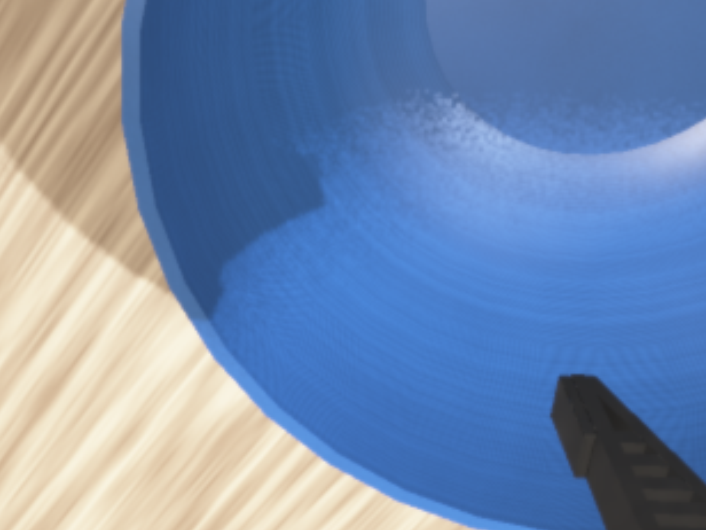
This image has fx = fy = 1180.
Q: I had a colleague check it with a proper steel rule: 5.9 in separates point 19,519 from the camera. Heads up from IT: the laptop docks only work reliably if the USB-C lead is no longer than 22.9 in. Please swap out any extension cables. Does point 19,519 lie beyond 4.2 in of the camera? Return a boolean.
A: true
